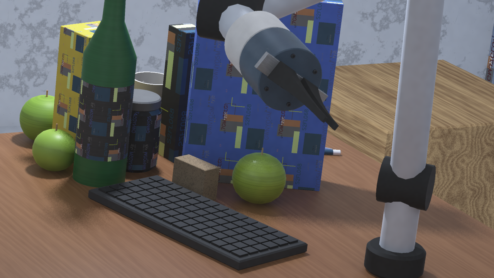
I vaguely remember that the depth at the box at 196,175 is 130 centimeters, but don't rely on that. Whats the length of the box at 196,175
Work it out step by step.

Depth ≈ 270.9 cm
Endpoints: (173, 165), (217, 184)
Size in the image = √((217 - 173)² + (184 - 165)²) = 48 px
Focal length ≈ 1900 px
Real size = depth × size in the image / focal length = 270.9 × 48 / 1900 = 6.8 cm
